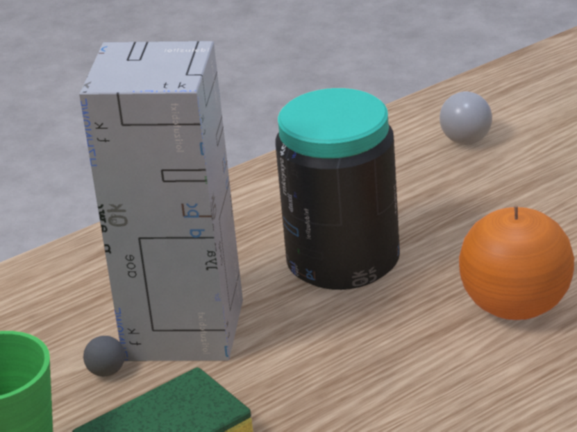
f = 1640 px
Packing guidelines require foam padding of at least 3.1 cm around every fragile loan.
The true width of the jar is 8 cm.
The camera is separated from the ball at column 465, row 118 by 130.1 cm.
